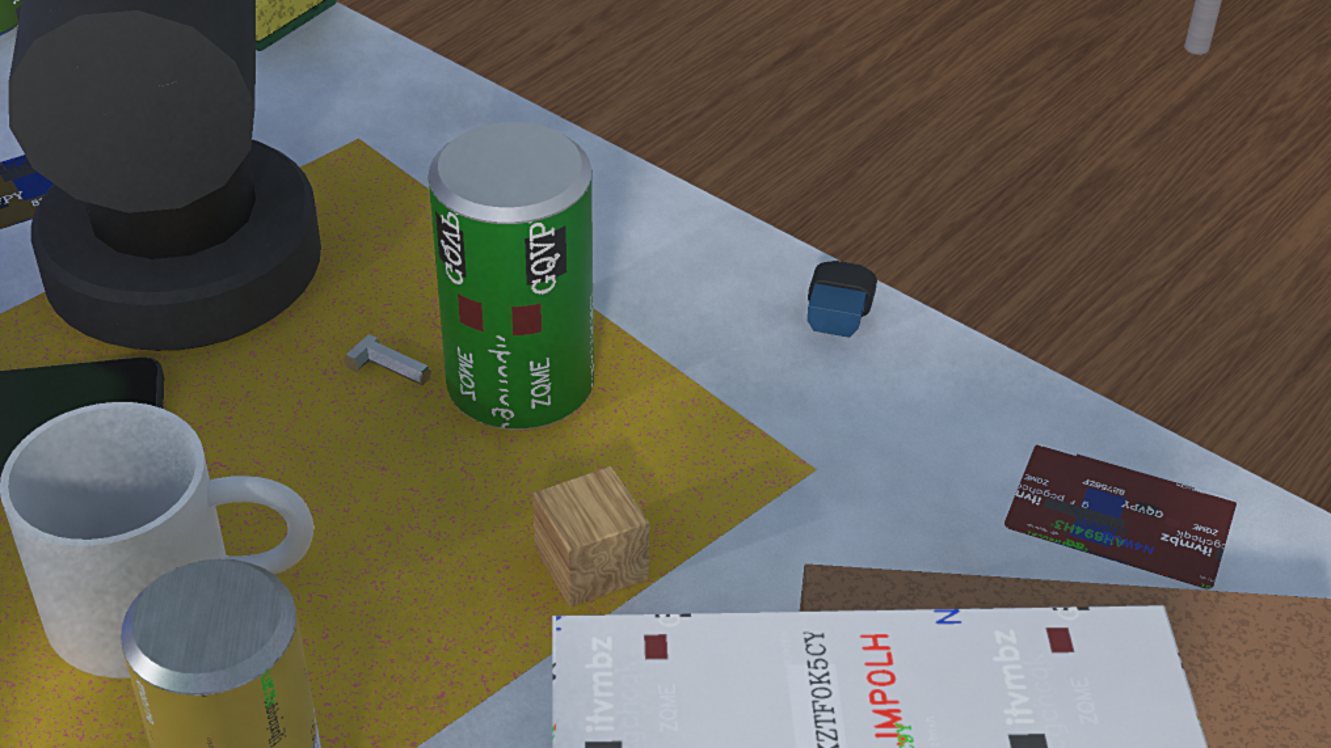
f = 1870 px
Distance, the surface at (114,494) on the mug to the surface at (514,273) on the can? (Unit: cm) That's roughly 18.4 cm.
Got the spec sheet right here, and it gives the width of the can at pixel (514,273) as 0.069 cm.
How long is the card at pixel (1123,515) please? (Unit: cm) It's about 8.6 cm long.
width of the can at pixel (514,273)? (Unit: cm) I think there's been a mix-up: it looks like 6.4 cm, not 0.069 cm.
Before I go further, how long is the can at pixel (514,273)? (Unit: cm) around 13.2 cm
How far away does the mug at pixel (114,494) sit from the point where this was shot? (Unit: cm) Depth: 74.9 cm.
